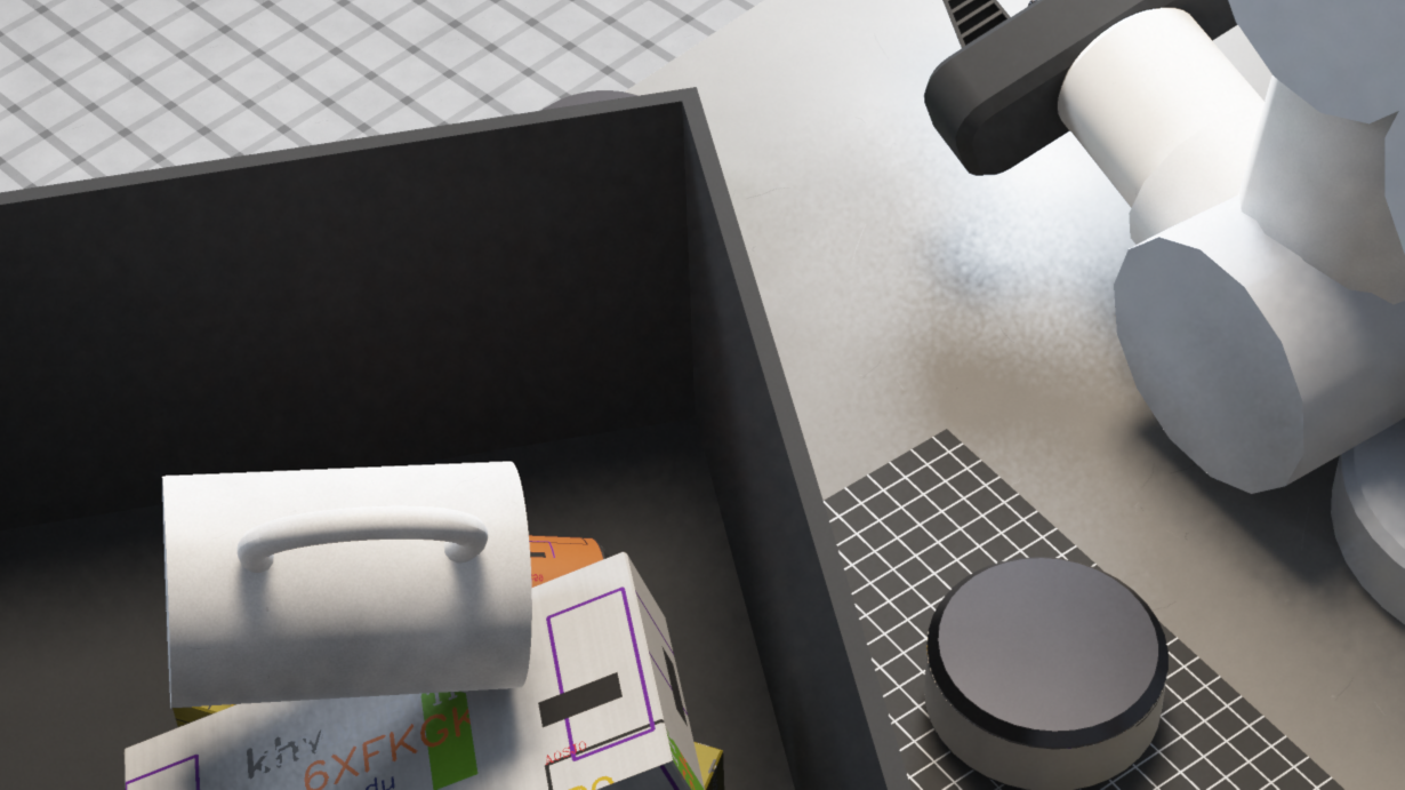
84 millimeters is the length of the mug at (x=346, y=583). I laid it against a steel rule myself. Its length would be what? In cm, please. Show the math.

Physical size ≈ 8.4 cm, as given
Answer: 8.4 cm
